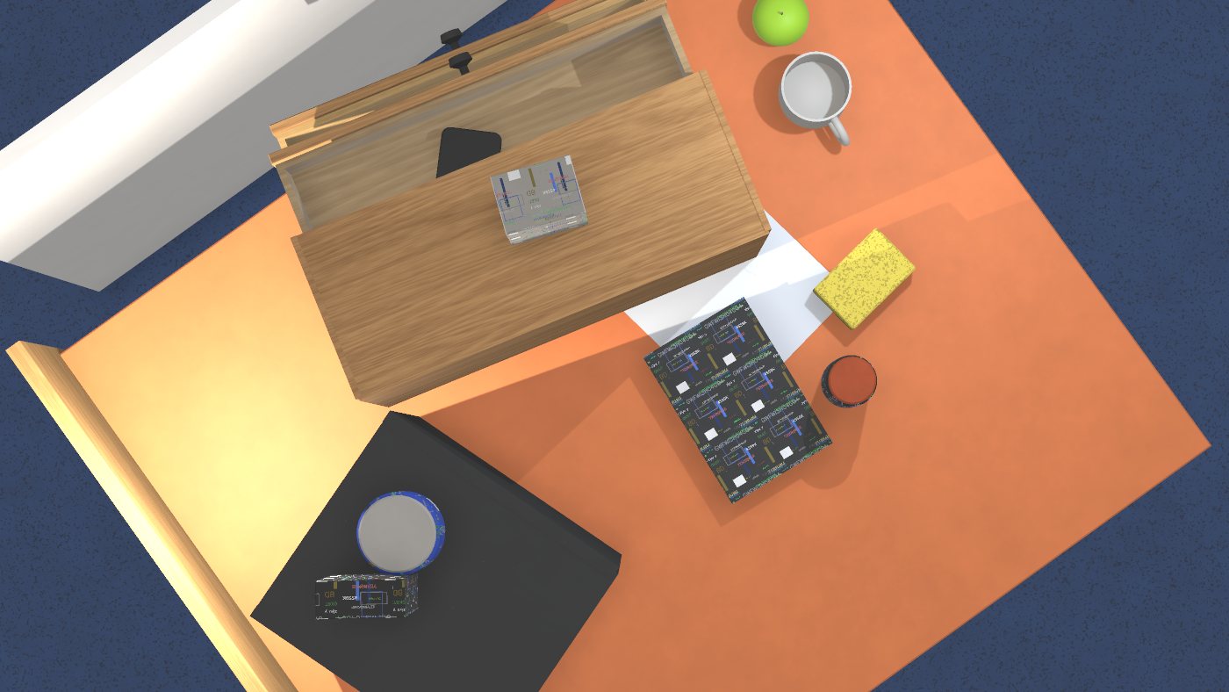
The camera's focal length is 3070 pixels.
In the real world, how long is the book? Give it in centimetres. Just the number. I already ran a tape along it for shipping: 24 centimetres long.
24
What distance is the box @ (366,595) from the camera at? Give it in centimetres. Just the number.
362
